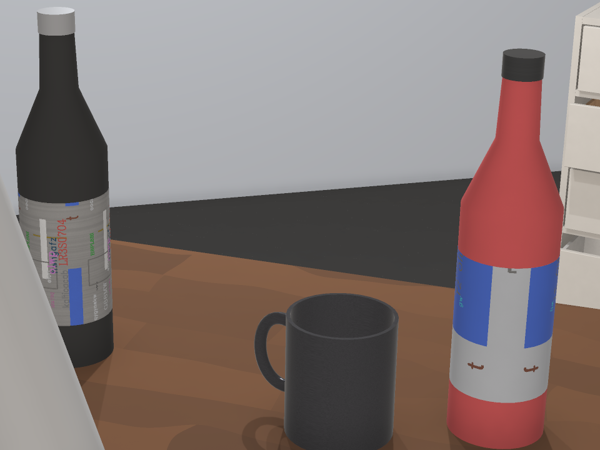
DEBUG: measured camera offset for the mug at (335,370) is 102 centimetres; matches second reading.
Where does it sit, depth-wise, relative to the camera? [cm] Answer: 102 centimetres
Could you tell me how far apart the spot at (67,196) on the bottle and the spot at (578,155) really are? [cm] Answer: approx. 200 centimetres
